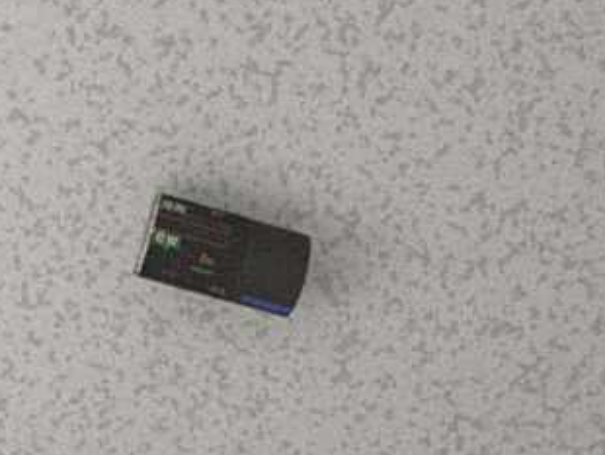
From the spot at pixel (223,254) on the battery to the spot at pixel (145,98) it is 6.7 cm.
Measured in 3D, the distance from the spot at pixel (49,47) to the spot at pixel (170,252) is 8.9 cm.
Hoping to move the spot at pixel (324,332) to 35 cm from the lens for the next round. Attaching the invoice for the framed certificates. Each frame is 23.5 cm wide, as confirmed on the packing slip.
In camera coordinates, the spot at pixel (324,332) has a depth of 37.3 cm.
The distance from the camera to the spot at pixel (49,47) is 32.1 cm.
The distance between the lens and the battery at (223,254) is 32.2 cm.
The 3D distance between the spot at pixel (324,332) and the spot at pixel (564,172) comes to 11.5 cm.
